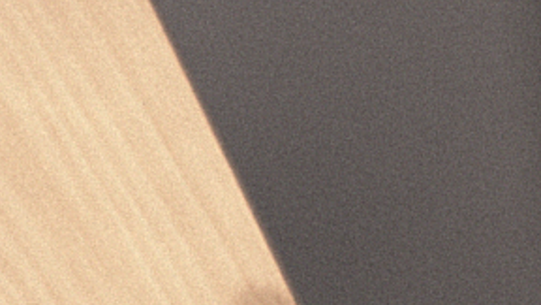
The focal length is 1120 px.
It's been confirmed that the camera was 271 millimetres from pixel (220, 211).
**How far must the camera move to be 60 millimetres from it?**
That comes to 211 millimetres.

